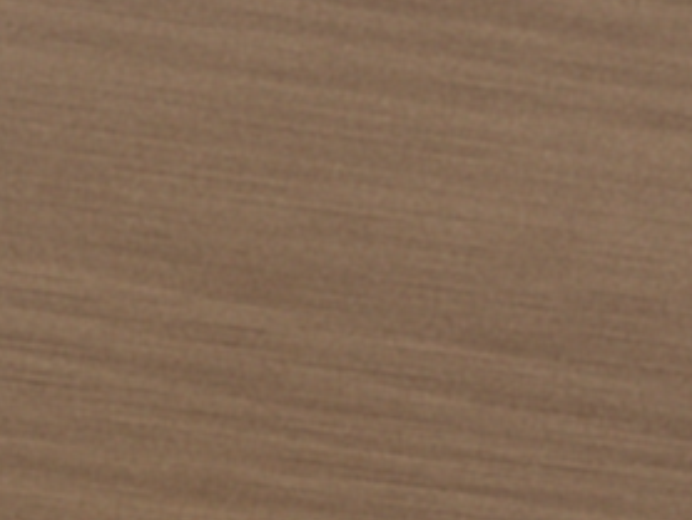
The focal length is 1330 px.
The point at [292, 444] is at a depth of 12 centimetres.
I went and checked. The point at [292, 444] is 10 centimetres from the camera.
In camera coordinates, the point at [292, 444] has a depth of 10 centimetres.
